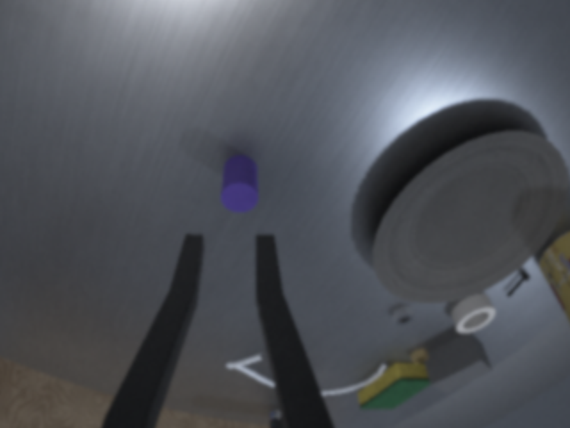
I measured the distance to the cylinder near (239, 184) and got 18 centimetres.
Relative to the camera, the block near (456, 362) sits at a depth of 34 centimetres.
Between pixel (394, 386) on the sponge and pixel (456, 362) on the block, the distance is 7 centimetres.
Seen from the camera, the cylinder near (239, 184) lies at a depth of 18 centimetres.
